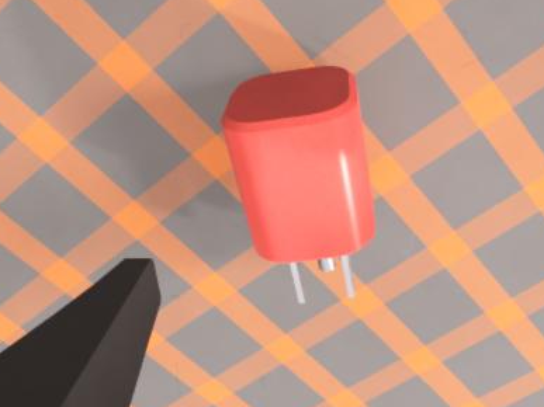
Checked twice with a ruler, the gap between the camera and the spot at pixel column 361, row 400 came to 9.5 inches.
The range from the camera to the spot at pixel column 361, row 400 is 9.5 inches.
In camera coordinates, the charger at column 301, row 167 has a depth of 5.8 inches.
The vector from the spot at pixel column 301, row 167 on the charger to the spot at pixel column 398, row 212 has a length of 2.3 inches.
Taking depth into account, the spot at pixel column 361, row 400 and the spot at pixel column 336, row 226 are 4.5 inches apart.
